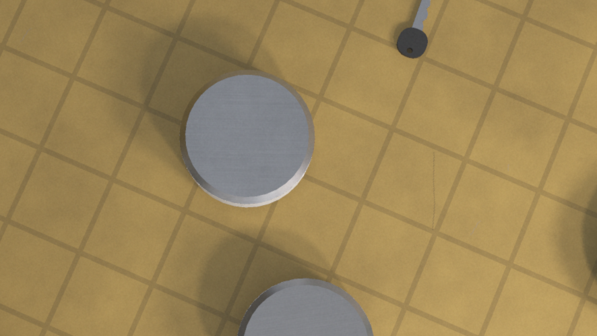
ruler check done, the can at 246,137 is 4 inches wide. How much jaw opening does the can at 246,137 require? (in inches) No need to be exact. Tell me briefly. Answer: 4 inches
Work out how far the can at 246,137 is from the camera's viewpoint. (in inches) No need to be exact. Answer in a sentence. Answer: It's 32 inches away.
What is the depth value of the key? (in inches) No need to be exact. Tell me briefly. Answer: 34 inches from the camera.
